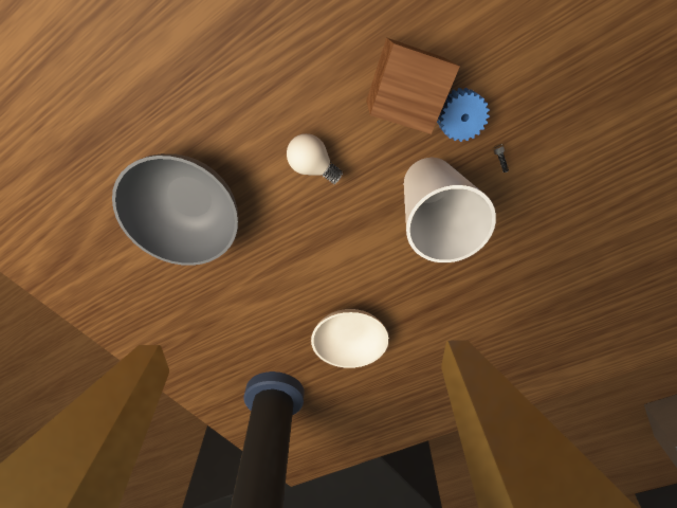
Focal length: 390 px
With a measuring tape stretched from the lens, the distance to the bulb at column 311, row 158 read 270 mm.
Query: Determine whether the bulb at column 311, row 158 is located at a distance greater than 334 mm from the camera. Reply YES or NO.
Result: NO.
